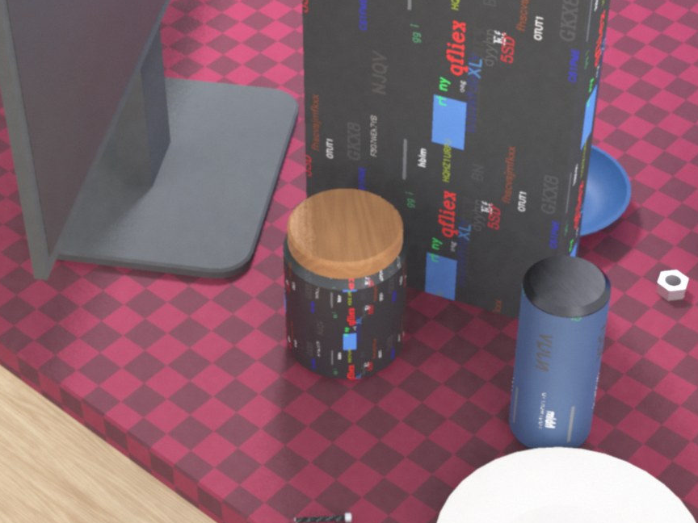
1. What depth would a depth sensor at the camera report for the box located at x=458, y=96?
roughly 1.064 metres
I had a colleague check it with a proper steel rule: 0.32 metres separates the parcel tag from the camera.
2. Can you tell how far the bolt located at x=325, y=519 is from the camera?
roughly 1.039 metres
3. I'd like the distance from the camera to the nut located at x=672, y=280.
roughly 1.196 metres
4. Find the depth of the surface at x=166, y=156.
roughly 1.289 metres
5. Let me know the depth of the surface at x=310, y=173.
roughly 1.163 metres
